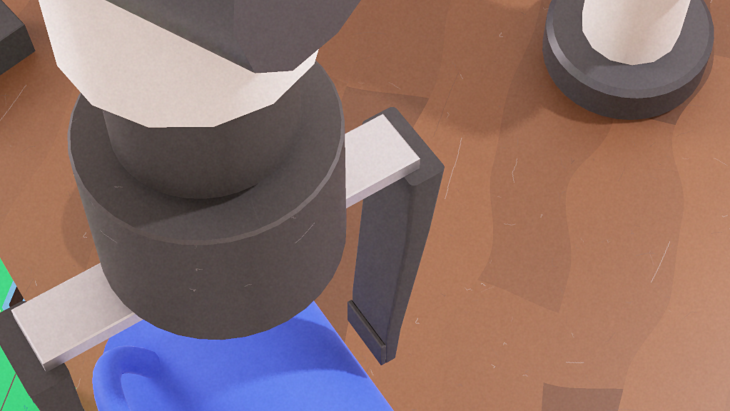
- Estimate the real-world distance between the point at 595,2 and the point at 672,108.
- 9.7 cm
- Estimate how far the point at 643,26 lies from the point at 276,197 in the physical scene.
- 56.9 cm
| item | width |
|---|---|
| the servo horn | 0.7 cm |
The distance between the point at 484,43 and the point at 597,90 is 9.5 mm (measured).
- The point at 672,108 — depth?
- 93.2 cm
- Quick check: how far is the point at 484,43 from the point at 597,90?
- That 9.5 mm doesn't fit this picture. I'd estimate 9.5 cm.
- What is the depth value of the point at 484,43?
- 96.6 cm
